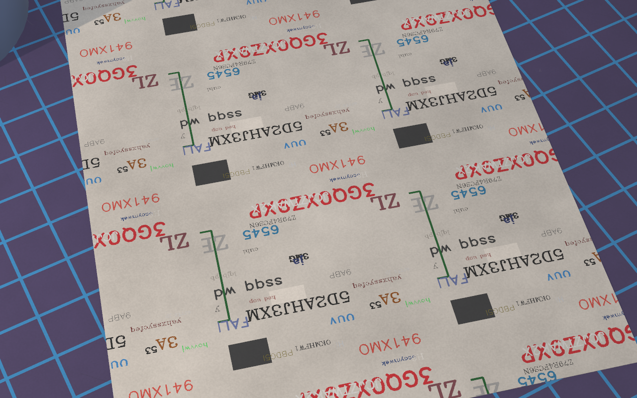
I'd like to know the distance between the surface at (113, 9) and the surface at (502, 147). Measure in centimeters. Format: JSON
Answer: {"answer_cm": 20.7}
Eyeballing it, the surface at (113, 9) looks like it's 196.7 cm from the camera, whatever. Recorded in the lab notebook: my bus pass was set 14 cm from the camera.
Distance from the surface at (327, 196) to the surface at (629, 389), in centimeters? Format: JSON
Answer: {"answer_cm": 15.2}
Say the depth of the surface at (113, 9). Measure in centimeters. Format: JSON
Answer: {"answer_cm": 58.6}
